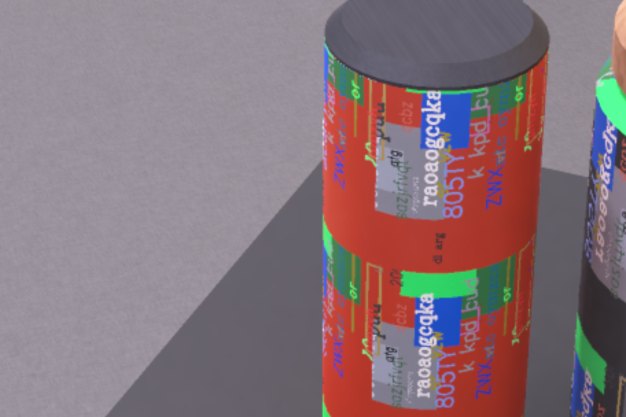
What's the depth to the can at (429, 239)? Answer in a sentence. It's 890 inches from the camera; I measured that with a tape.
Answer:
It looks closer to 20 inches, so I'd double-check that 890 inches.
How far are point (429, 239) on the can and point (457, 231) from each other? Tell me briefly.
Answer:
Looks like 0.3 inches.
